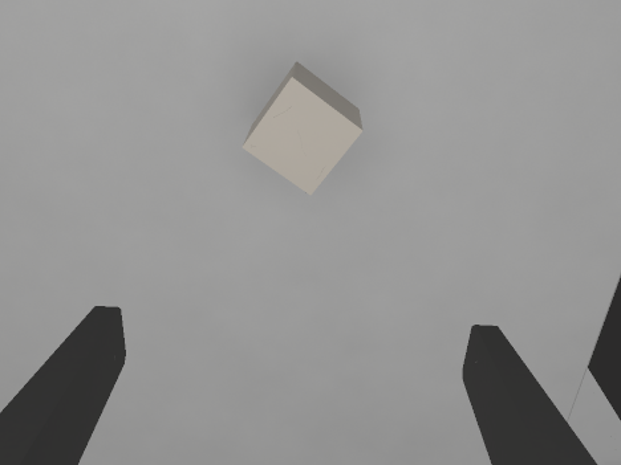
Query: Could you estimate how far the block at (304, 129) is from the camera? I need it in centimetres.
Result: 23 centimetres
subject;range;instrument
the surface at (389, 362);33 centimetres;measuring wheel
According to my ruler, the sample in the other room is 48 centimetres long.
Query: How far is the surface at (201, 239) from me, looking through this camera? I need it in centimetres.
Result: 29.7 centimetres
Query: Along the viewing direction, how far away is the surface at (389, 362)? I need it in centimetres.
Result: 33 centimetres
